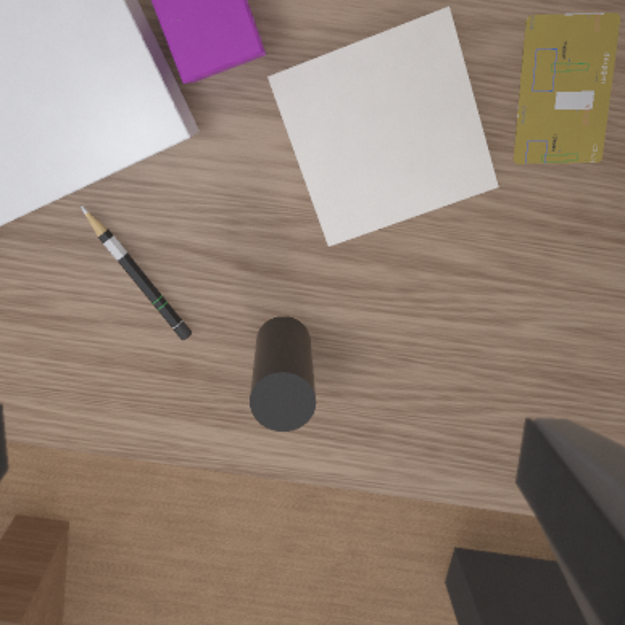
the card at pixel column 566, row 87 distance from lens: 15 in
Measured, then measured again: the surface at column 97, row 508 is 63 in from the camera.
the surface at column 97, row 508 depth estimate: 63 in
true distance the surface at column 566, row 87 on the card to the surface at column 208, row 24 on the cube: 8 in
